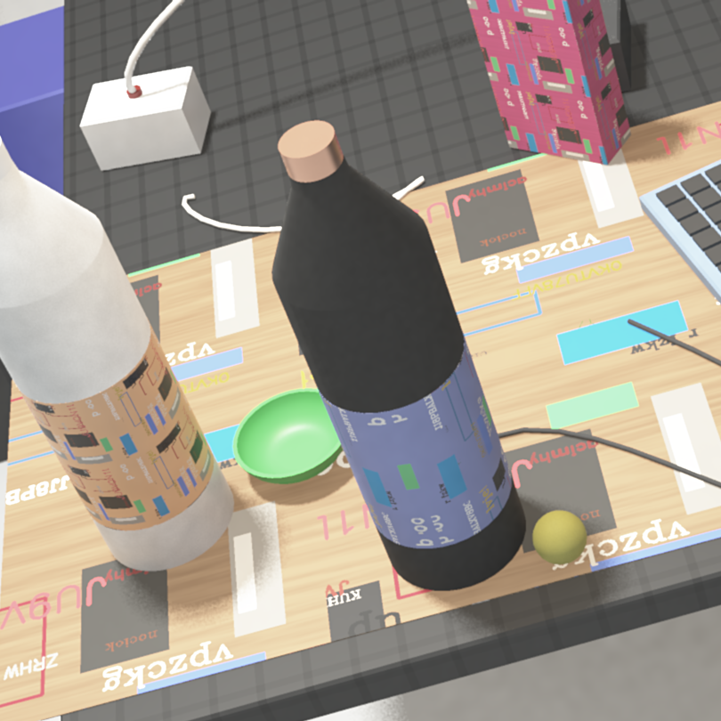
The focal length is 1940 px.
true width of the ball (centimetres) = 3
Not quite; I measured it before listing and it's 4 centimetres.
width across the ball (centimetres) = 4
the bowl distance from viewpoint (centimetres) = 165
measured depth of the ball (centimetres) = 145
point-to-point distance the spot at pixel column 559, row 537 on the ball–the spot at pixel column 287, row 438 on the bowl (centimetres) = 31
